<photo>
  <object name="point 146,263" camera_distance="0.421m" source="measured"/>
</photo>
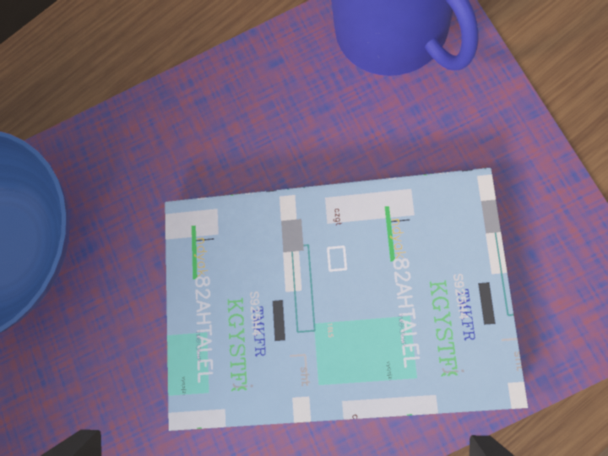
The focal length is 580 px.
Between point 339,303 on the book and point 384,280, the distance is 0.033m.
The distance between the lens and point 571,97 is 0.413m.
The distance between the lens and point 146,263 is 0.421m.
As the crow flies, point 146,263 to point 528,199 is 0.274m.
